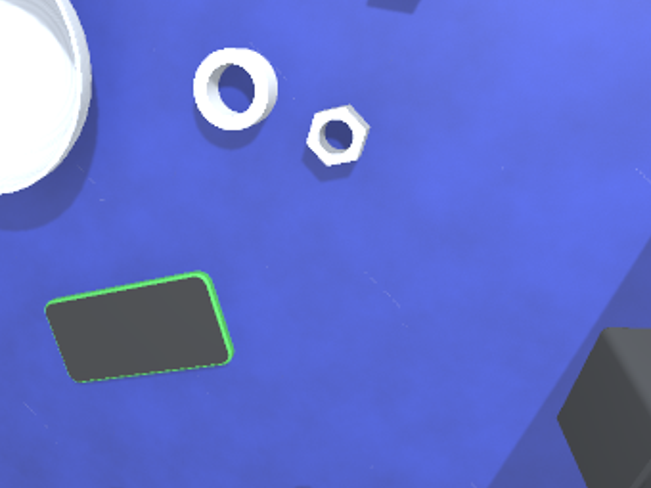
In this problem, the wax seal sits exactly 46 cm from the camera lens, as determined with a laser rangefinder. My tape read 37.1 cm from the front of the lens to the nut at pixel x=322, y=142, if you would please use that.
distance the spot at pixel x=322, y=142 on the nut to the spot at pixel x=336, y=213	5.1 cm.
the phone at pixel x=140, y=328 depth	45.1 cm.
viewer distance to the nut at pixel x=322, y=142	37.1 cm.
